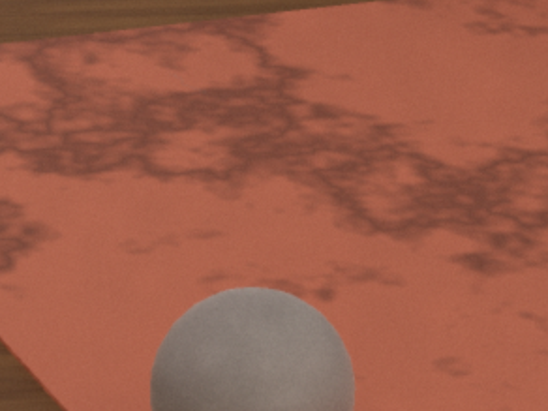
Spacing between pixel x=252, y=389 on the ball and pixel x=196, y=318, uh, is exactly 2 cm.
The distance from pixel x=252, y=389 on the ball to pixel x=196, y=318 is 2 cm.
